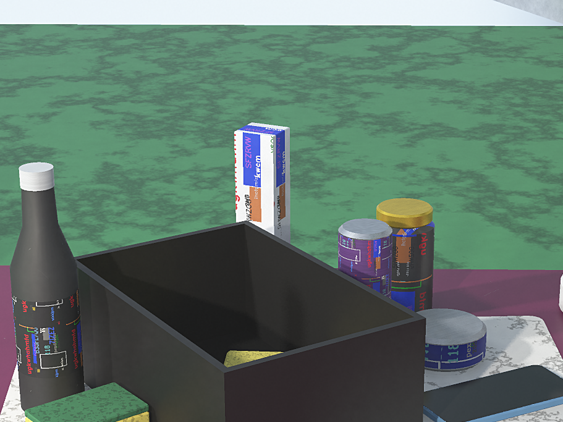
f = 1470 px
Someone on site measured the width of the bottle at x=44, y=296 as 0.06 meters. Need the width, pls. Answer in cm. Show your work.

Physical size: about 6.0 cm (from the question)
There's nothing to calculate: the width is 6.0 cm.
